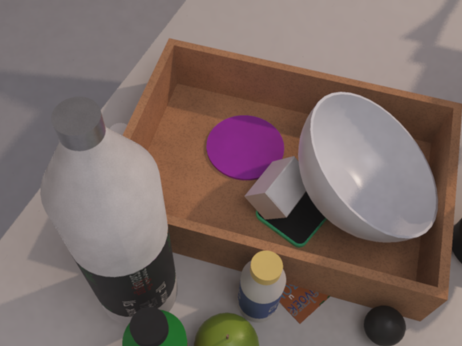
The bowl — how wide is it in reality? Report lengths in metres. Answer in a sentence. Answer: The span of the bowl from edge to edge is 0.177 metres.
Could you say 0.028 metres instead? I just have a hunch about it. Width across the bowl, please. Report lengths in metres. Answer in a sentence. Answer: The width across the bowl works out to 0.177 metres.
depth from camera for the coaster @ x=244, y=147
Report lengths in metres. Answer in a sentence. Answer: The z-distance from the camera to the coaster @ x=244, y=147 is 0.669 metres.
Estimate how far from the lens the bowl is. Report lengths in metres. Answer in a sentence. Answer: Seen from the camera, the bowl lies at a depth of 0.634 metres.
